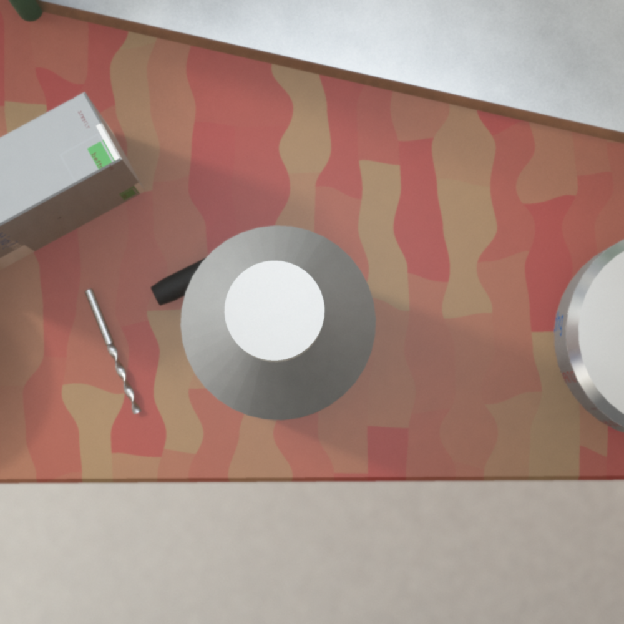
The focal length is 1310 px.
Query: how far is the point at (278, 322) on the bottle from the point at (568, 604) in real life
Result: ~95.9cm
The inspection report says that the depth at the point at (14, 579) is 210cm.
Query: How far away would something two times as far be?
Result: 420cm
